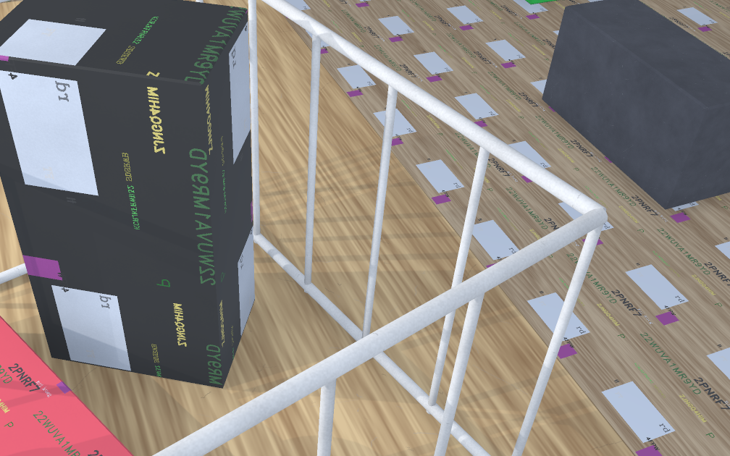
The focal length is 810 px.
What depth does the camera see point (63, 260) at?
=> 35.6 cm
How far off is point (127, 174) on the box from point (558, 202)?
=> 143.5 cm
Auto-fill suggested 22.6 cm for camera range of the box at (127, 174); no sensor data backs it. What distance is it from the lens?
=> 31.8 cm
